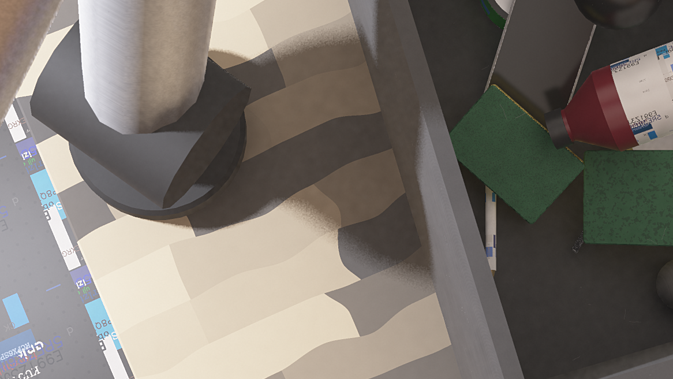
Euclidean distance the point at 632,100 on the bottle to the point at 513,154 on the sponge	11 cm
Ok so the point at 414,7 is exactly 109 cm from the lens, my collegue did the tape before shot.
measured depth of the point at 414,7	109 cm
